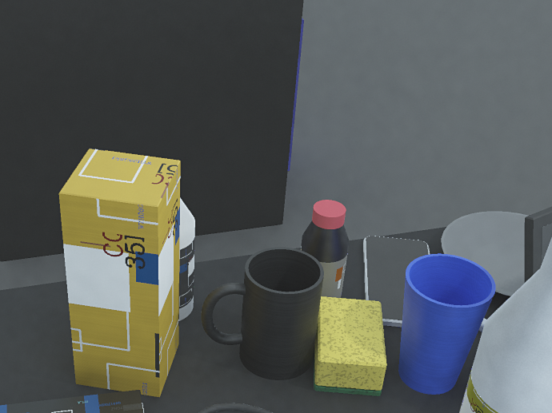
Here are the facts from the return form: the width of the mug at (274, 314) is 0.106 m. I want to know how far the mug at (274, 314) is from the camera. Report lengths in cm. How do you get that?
Actual span ≈ 10.6 cm, as given
Endpoints: (203, 303), (317, 318)
Span in the image = √((317 - 203)² + (318 - 303)²) = 115 px
Focal length ≈ 870 px
Distance = focal length × actual span / span in the image = 870 × 10.6 / 115 = 80.2 cm
